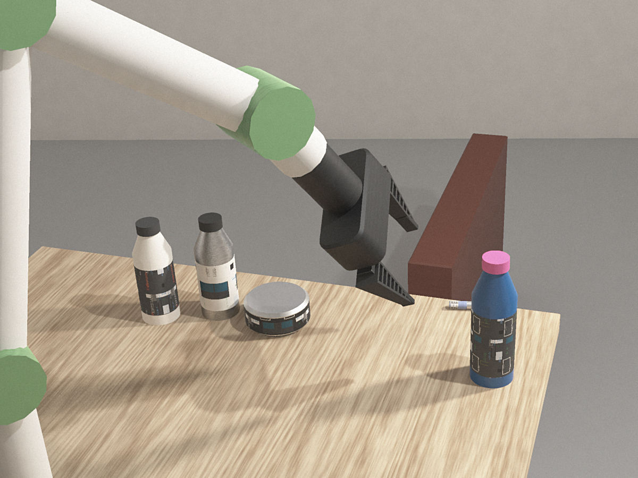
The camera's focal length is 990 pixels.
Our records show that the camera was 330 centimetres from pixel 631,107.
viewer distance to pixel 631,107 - 330 centimetres.
